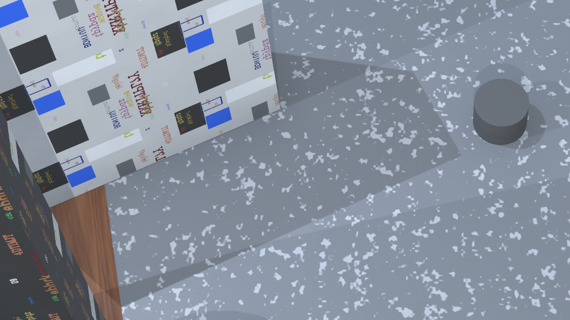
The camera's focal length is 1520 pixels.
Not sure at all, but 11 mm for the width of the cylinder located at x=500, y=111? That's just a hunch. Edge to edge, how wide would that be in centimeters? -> About 3.6 cm across.
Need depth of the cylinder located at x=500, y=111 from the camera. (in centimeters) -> That's 101 cm.
